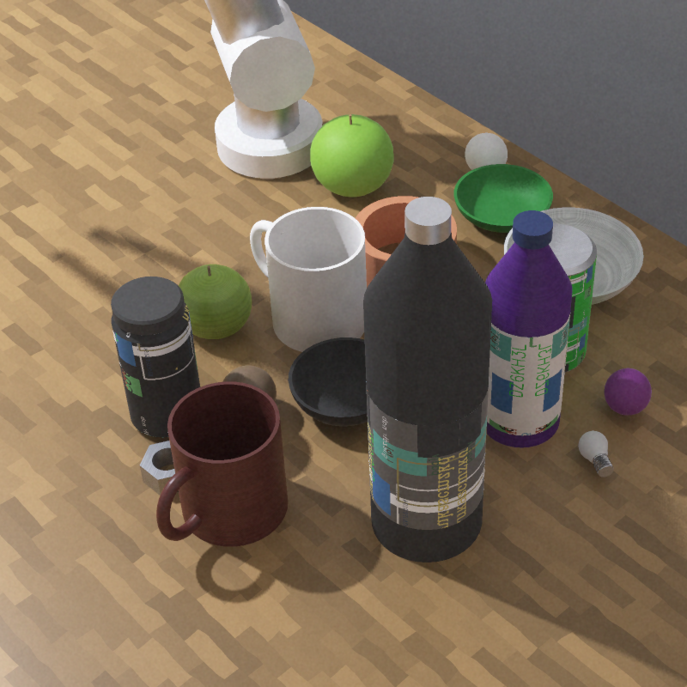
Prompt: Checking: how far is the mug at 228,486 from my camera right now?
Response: About 108.6 centimetres.

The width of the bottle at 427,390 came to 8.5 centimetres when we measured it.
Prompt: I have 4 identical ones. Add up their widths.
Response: 34 centimetres.

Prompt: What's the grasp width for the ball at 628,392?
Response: About 3.8 centimetres.

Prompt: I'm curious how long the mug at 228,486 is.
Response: About 12.6 centimetres.

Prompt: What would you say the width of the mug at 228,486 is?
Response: About 8.6 centimetres.

